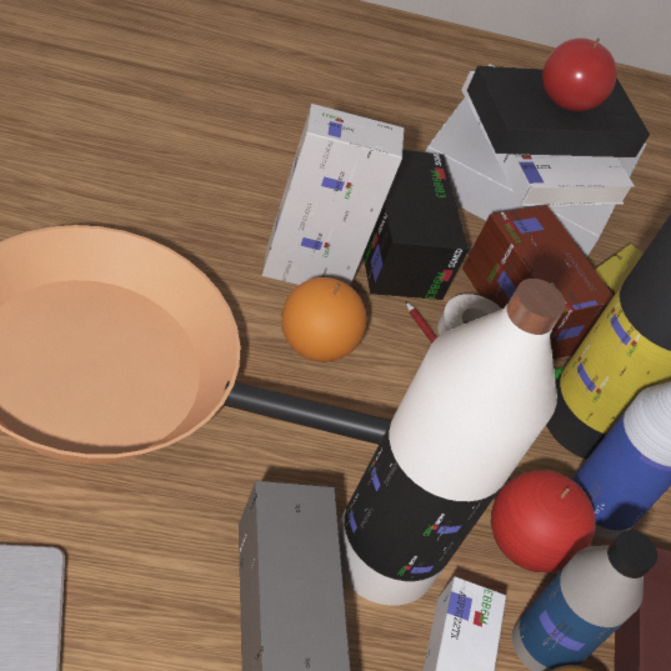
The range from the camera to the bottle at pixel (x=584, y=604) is 78.3 centimetres.
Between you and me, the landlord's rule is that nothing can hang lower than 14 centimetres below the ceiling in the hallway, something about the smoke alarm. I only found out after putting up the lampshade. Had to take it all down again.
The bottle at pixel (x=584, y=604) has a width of 5.4 centimetres.
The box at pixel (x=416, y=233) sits 102.9 centimetres from the camera.
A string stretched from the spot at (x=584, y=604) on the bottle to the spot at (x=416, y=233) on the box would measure 38.8 centimetres.
